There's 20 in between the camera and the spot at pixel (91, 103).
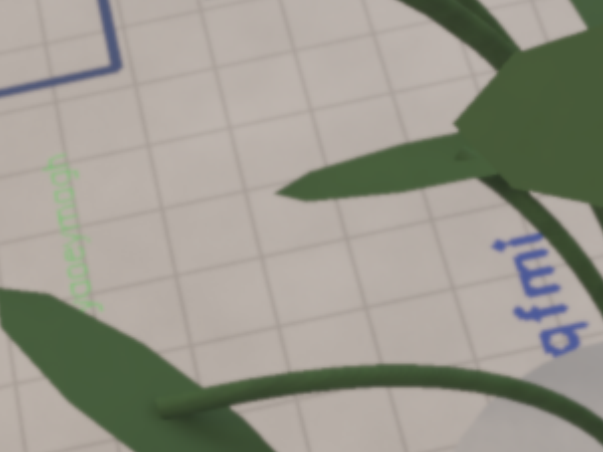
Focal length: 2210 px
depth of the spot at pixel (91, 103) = 20 in
